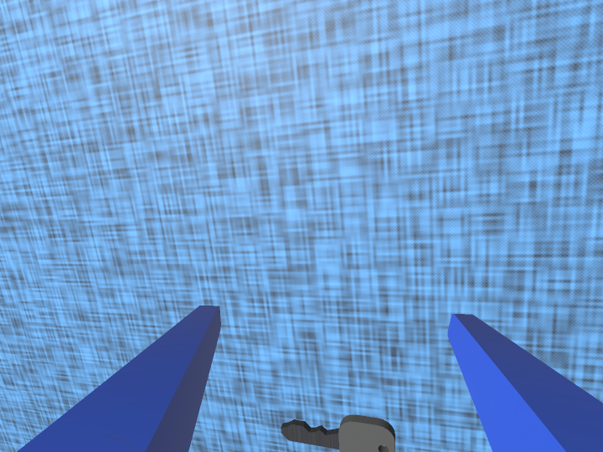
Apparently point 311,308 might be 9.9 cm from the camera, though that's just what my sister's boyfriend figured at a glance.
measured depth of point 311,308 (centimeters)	13.8
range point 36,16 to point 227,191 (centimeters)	9.7
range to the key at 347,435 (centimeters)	14.4
